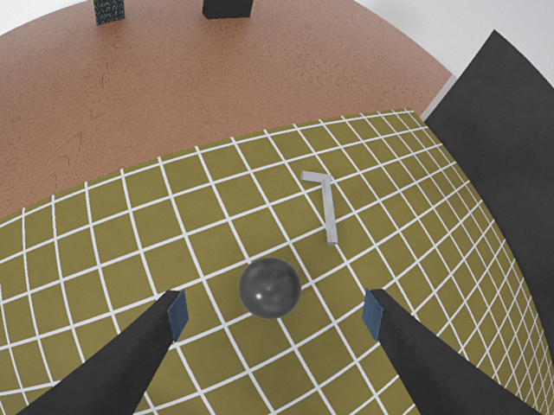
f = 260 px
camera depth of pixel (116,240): 0.175 metres.
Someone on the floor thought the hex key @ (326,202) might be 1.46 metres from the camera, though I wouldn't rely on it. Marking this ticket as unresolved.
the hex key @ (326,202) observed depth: 0.229 metres.
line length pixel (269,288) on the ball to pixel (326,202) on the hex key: 0.11 metres.
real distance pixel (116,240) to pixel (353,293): 0.198 metres.
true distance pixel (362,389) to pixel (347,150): 0.243 metres.
